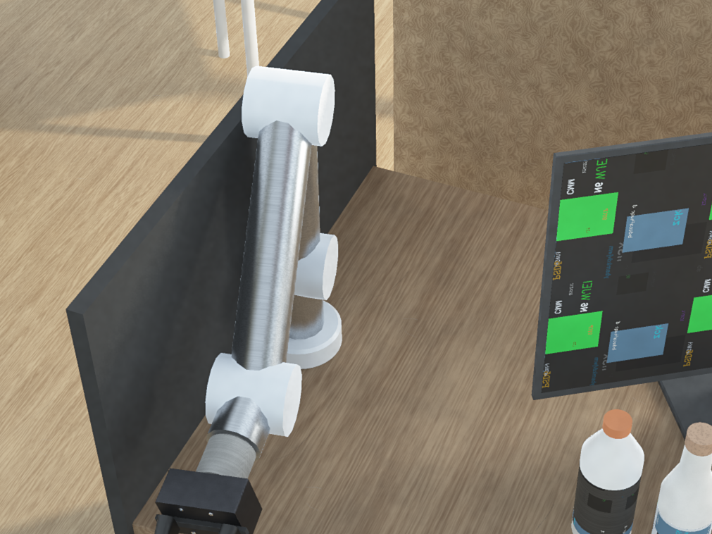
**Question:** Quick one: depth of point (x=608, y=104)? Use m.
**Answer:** Depth: 2.05 metres.

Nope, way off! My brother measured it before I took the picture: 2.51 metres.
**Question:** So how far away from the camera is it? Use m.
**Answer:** It's 2.51 metres, as stated.

